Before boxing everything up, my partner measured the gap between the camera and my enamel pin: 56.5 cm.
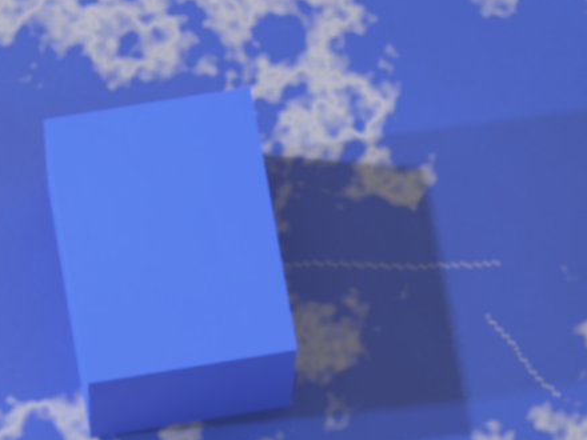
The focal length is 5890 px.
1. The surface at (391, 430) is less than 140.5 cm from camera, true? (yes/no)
yes
